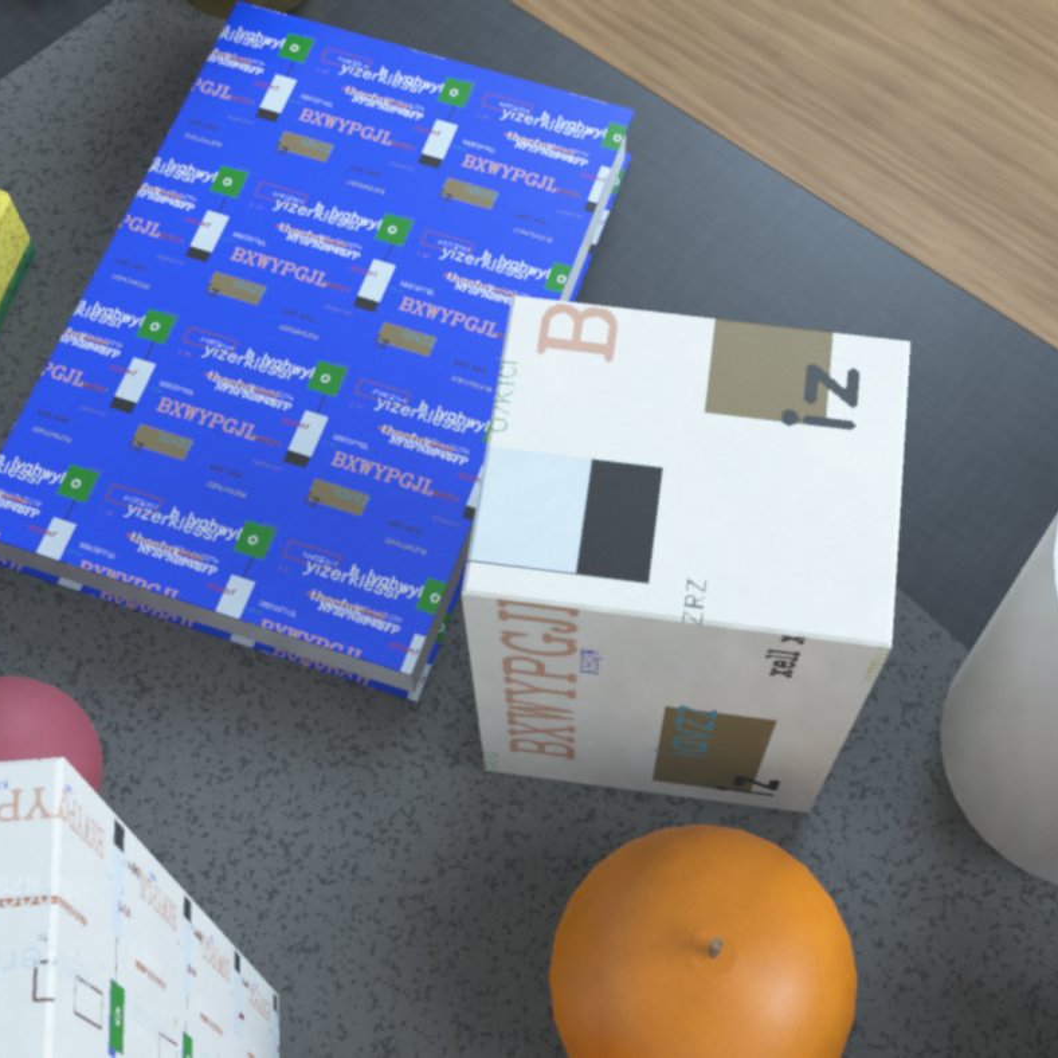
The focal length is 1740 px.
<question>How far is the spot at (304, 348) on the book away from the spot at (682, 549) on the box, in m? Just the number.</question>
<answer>0.172</answer>
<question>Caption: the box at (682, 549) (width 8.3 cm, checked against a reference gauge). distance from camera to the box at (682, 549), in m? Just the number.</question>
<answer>0.343</answer>
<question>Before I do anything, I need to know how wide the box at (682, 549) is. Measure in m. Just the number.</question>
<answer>0.083</answer>
